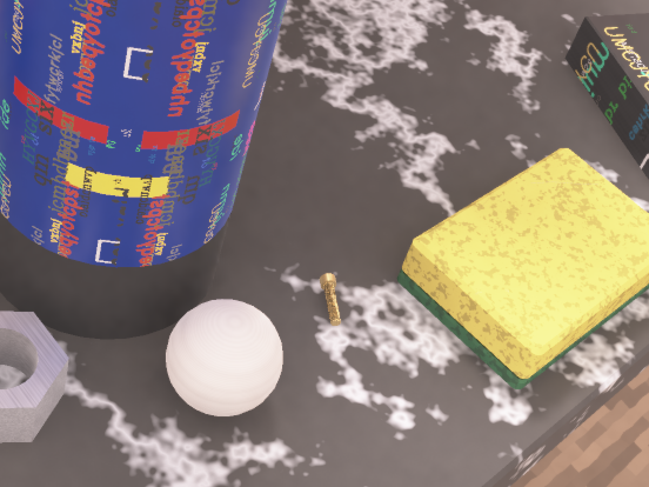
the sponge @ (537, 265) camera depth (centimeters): 48.3
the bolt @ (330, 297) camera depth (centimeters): 47.5
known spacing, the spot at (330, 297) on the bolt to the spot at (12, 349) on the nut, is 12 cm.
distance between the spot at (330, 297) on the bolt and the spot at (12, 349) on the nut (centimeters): 12
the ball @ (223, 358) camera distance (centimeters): 39.9
